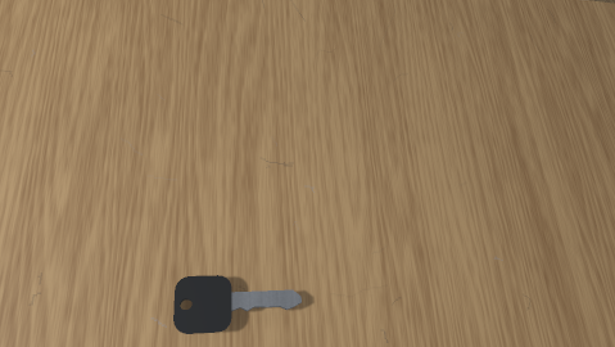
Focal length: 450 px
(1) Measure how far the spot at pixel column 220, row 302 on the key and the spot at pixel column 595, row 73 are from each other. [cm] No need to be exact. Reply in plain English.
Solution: From the spot at pixel column 220, row 302 on the key to the spot at pixel column 595, row 73 it is 23cm.
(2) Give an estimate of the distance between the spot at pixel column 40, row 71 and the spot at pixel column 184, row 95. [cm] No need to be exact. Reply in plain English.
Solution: A string stretched from the spot at pixel column 40, row 71 to the spot at pixel column 184, row 95 would measure 6cm.
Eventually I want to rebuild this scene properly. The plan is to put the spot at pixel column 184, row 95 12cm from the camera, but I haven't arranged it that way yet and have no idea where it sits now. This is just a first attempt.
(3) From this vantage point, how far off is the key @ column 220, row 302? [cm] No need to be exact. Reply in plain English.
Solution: Measured from the camera, the key @ column 220, row 302 is 16cm away.
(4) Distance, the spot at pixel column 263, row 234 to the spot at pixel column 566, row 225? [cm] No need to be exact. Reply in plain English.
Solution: The vector from the spot at pixel column 263, row 234 to the spot at pixel column 566, row 225 has a length of 14cm.
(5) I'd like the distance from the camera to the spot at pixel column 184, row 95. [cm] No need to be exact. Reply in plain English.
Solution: Measured from the camera, the spot at pixel column 184, row 95 is 19cm away.
